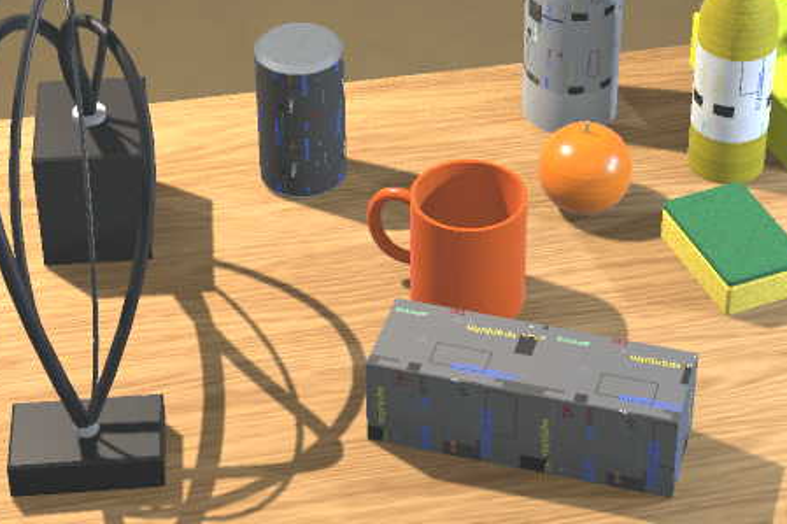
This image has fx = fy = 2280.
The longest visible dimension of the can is 0.13 m.
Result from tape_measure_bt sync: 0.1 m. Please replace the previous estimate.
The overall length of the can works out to 0.1 m.
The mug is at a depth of 1.19 m.
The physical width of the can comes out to 0.05 m.
